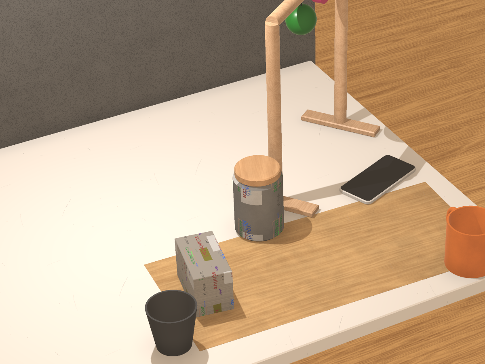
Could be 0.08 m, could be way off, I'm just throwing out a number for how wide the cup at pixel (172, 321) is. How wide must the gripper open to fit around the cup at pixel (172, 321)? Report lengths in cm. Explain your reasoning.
Depth ≈ 221.3 cm
Edge pixels: (150, 329), (195, 315)
Size in the image = √((195 − 150)² + (329 − 315)²) = 47 px
Focal length ≈ 1390 px
Physical size = depth × size in the image / focal length = 221.3 × 47 / 1390 = 7.5 cm
